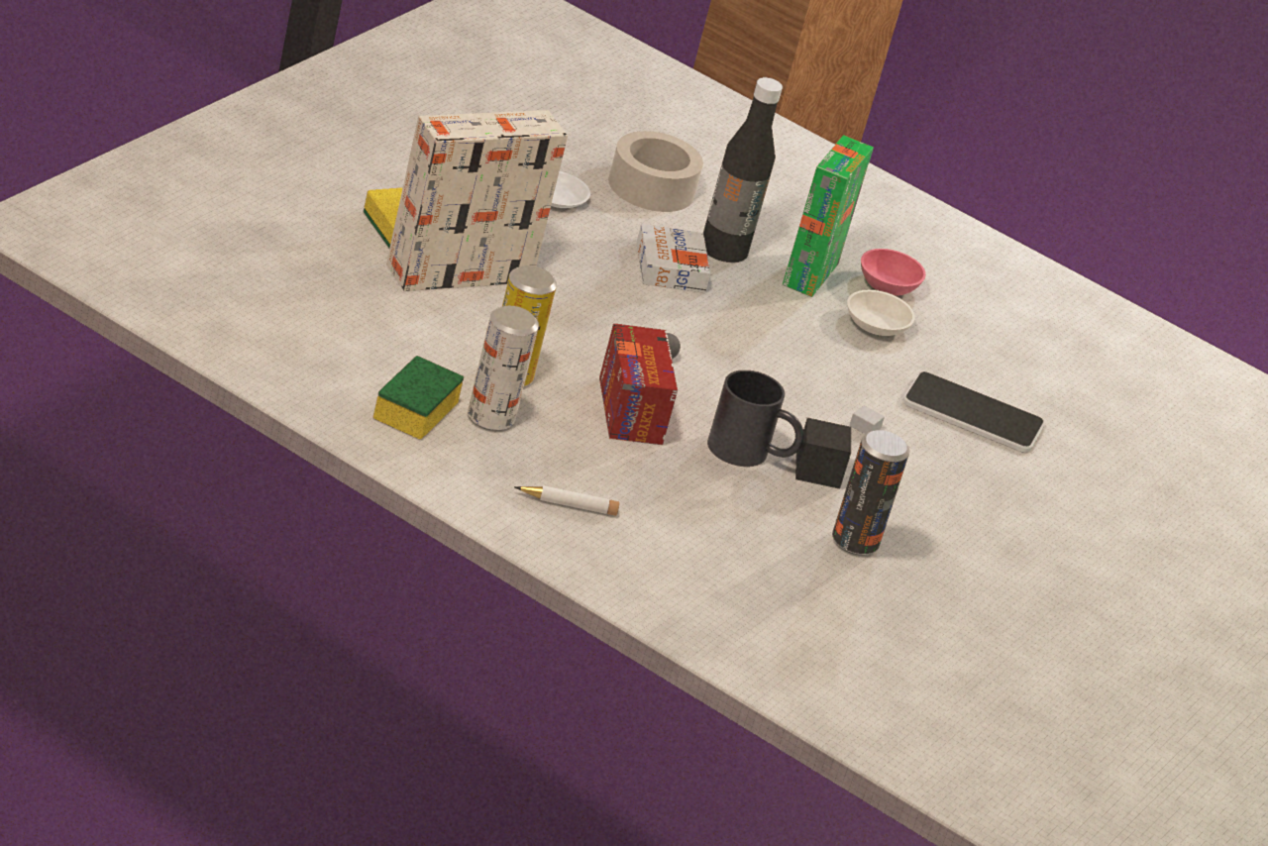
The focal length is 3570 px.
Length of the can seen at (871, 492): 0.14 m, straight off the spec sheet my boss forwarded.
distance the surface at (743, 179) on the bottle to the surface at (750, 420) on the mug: 0.42 m.
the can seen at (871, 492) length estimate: 0.14 m.
